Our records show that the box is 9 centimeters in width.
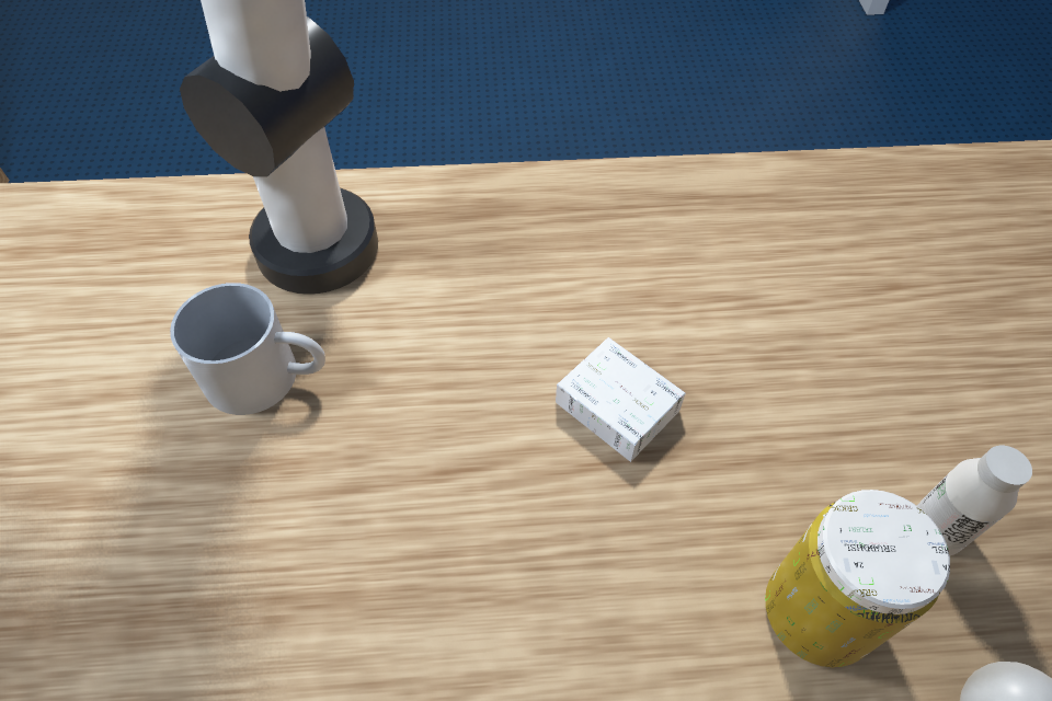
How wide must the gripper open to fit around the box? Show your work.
True size ≈ 9.0 cm (from the question)
So the width is 9.0 cm.
